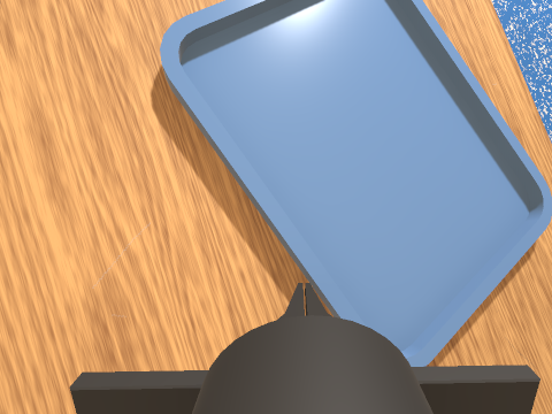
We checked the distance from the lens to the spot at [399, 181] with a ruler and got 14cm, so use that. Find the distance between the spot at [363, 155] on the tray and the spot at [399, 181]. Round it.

2cm

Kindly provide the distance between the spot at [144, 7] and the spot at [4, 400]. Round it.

15cm

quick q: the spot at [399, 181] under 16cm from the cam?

yes

